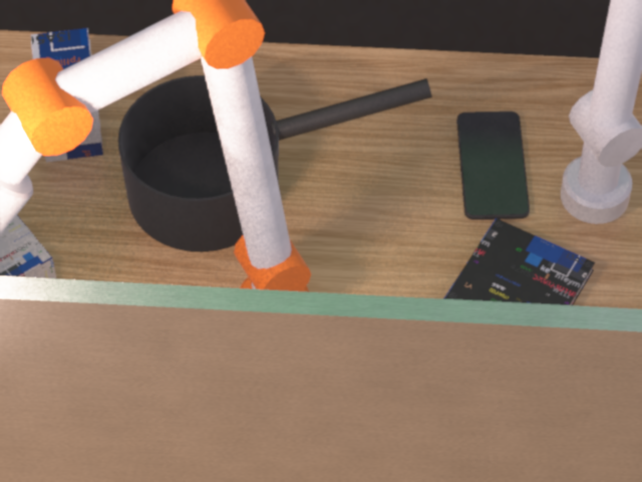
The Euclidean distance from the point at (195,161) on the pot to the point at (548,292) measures 1.4 ft.
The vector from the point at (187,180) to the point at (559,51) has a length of 2.6 ft.
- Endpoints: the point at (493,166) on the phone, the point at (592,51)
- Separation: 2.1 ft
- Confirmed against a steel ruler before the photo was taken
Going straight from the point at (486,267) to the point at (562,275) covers 0.3 ft.
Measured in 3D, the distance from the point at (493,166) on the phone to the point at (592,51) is 2.1 ft.
